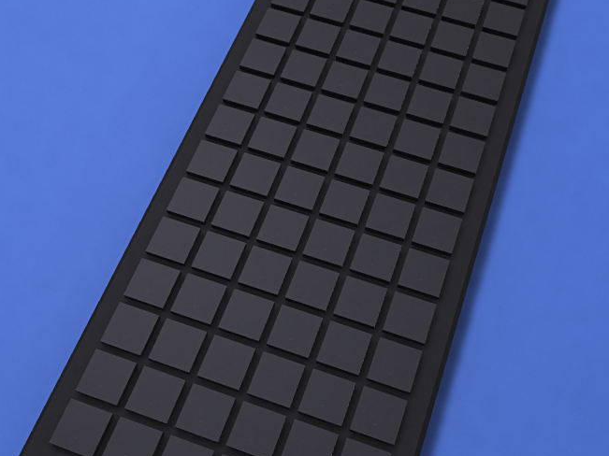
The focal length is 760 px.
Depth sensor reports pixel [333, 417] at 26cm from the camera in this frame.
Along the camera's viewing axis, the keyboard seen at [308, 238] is 29cm out.
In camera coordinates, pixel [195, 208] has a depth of 30cm.
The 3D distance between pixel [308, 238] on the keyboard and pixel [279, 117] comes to 6cm.
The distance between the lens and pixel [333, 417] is 26cm.
